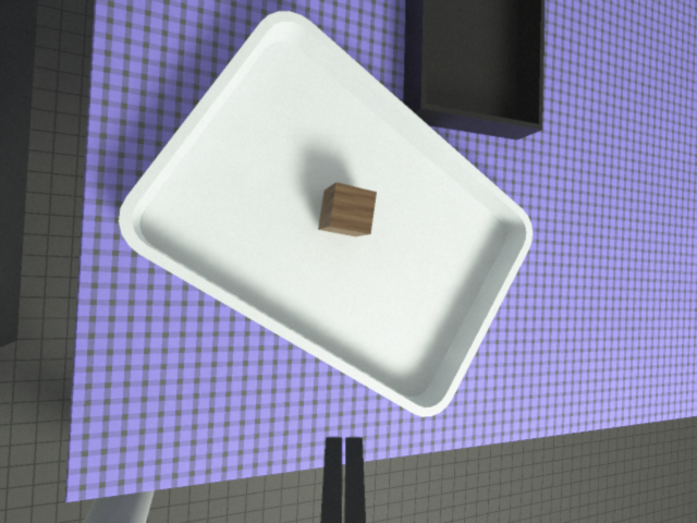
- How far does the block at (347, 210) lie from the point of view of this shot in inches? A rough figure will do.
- 12 inches
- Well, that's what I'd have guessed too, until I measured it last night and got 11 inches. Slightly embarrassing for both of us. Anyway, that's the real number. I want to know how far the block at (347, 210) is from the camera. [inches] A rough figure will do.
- 11 inches
